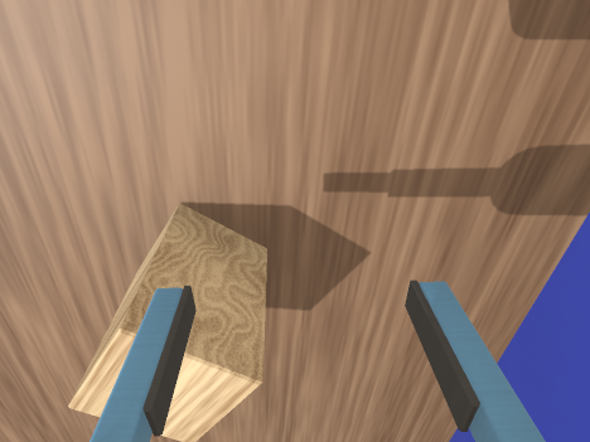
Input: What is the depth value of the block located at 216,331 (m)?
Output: 0.13 metres
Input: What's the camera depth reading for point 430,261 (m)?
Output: 0.204 metres
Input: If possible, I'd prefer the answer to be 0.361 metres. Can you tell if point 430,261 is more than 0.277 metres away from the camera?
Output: no
